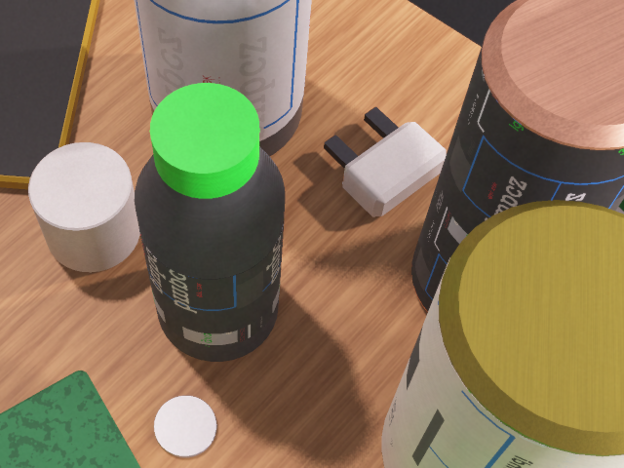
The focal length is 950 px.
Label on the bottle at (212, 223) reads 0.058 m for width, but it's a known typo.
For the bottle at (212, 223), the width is 0.043 m.
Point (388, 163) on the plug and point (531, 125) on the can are 0.133 m apart.
